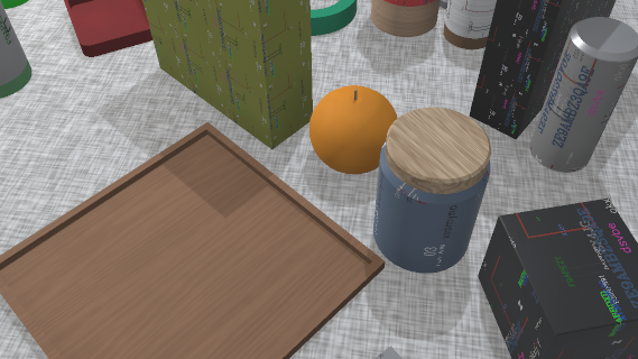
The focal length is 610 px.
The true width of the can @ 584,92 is 0.051 meters.
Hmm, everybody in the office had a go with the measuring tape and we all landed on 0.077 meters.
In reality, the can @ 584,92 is 0.077 meters wide.
